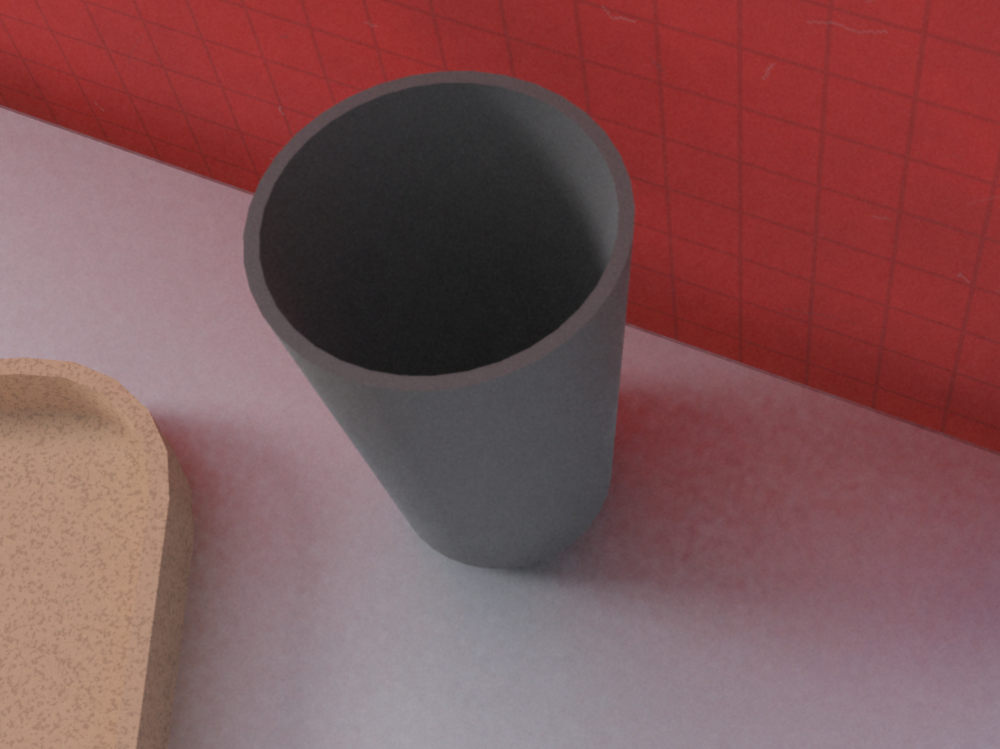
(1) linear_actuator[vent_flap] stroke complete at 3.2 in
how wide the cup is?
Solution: 2.7 in
